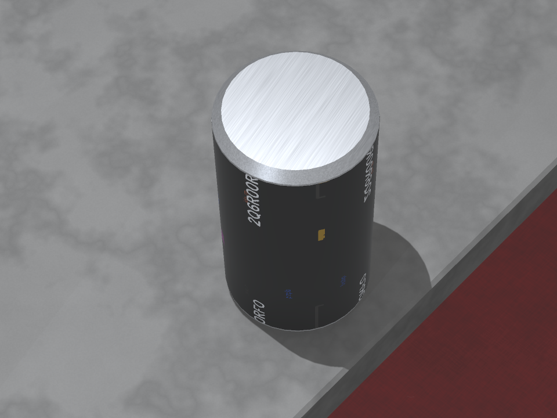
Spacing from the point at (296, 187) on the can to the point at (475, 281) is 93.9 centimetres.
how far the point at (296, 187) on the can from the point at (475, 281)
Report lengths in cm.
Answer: 93.9 centimetres.
